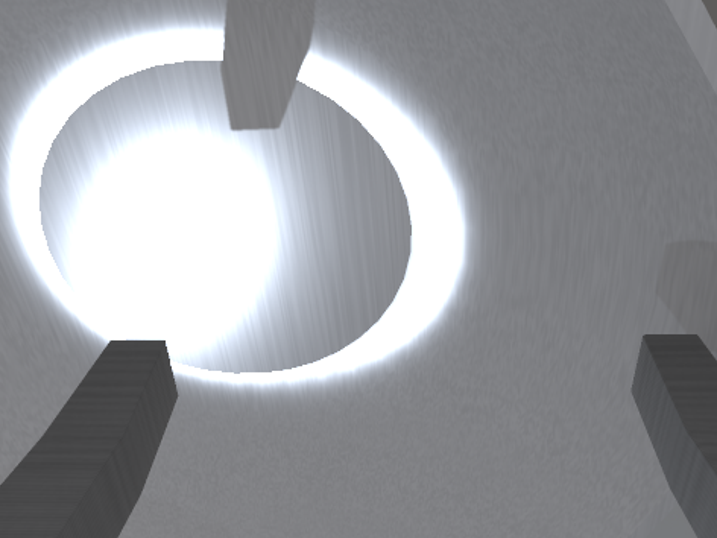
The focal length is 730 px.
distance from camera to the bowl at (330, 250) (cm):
14
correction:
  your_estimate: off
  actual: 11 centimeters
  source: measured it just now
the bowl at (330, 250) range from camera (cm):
11
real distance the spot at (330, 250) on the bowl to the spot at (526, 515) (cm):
5
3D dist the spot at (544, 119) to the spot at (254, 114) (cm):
4
